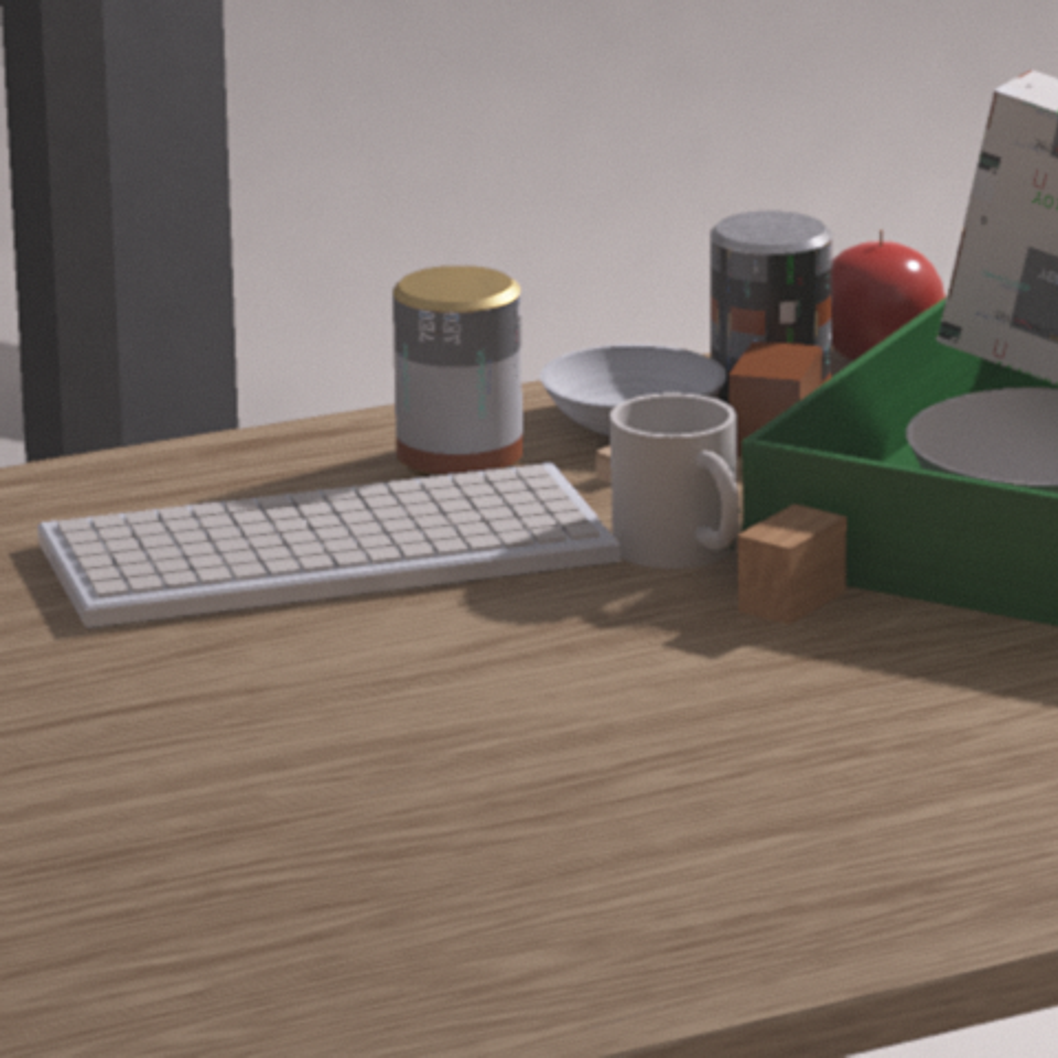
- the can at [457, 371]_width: 7 cm
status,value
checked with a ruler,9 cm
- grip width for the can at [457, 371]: 9 cm
